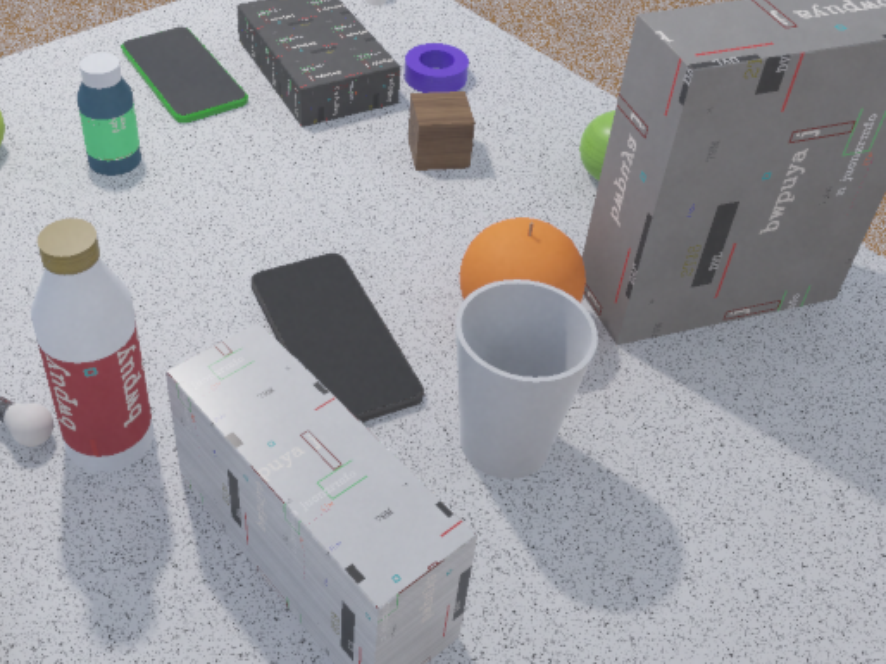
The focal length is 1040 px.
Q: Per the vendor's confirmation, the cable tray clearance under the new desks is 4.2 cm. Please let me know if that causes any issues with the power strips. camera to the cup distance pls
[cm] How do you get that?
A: Real span ≈ 6.8 cm
Edges: (459, 381), (583, 376)
Span in the image = √((583 − 459)² + (381 − 376)²) = 124 px
Distance from the camera = focal length × real span / span in the image = 1040 × 6.8 / 124 = 57.0 cm
